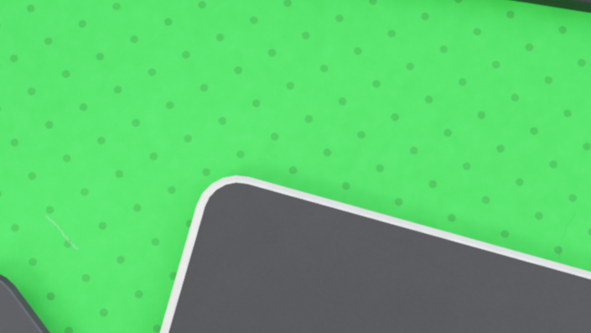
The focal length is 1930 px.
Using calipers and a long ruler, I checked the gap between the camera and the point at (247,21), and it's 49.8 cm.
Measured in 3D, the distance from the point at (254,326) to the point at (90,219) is 5 cm.
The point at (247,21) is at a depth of 49.8 cm.
